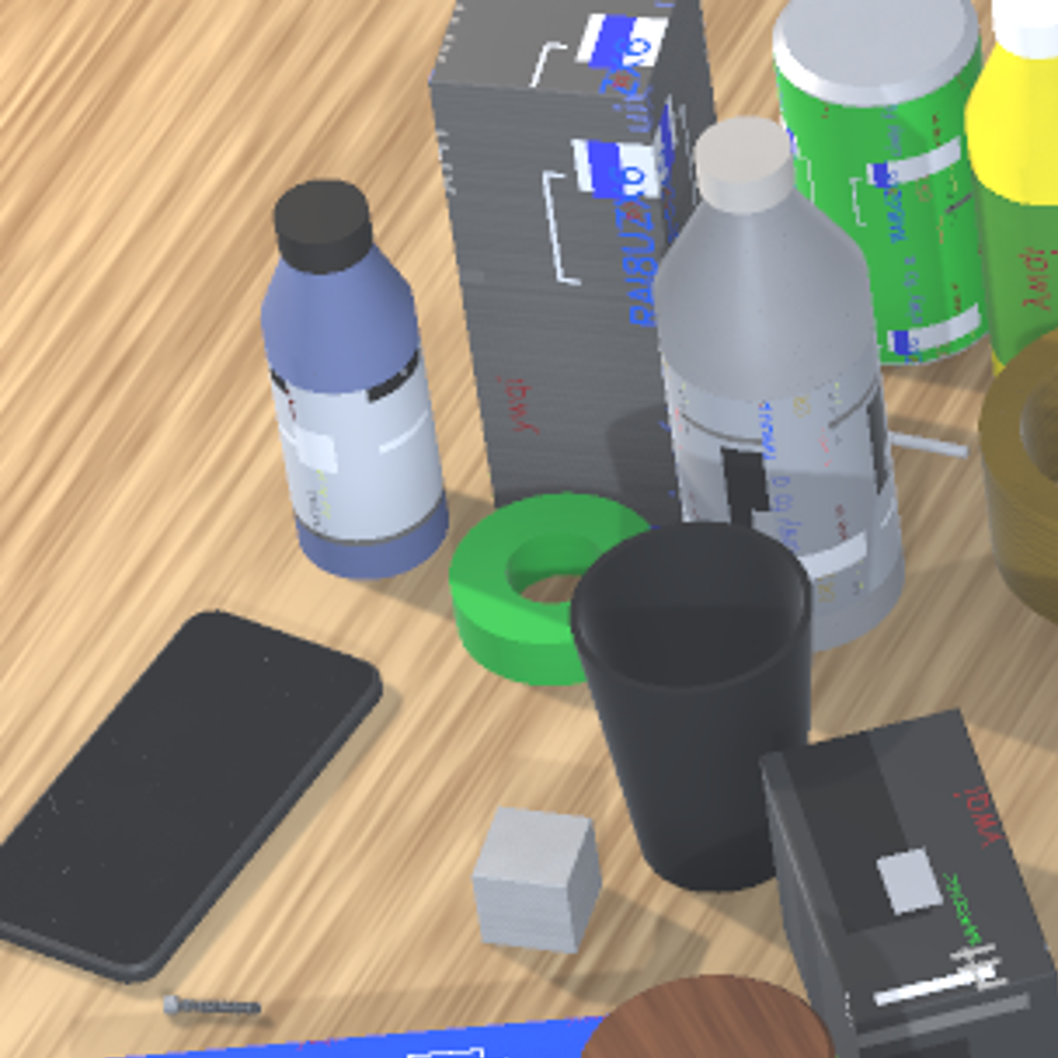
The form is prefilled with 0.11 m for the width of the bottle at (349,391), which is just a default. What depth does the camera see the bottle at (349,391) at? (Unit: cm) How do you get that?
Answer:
Physical size ≈ 4.8 cm
Edge pixels: (272, 391), (423, 366)
Size in pixels = sqrt((423 - 272)^2 + (391 - 366)^2) = 153 px
Focal length ≈ 12370 px
Depth = focal length * physical size / size in pixels = 12370 * 4.8 / 153 = 388.1 cm
